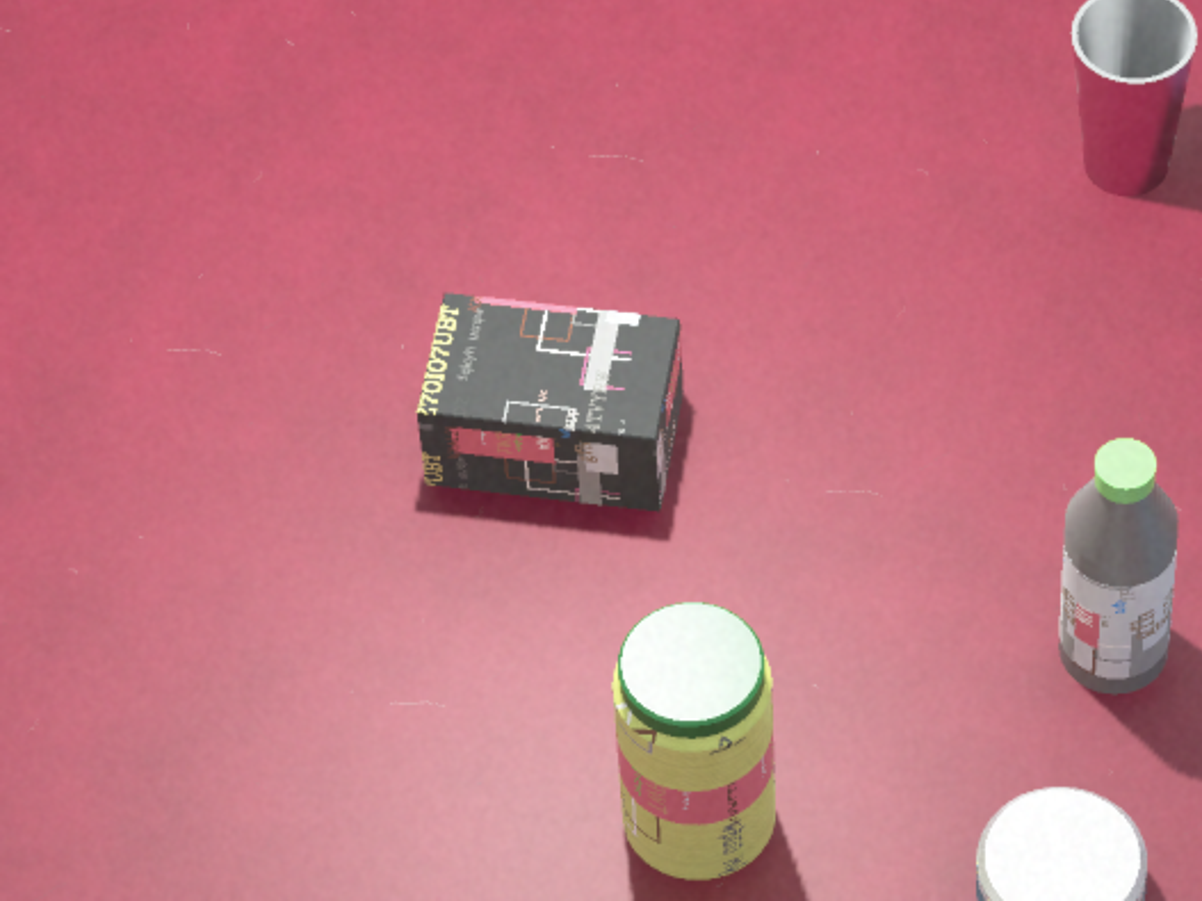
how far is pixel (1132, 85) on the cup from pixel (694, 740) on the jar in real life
I get 0.48 m.
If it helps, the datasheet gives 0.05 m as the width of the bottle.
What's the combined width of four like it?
That would be 0.2 m.
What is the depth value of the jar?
The camera is 2.39 m from the jar.
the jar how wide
0.07 m wide.
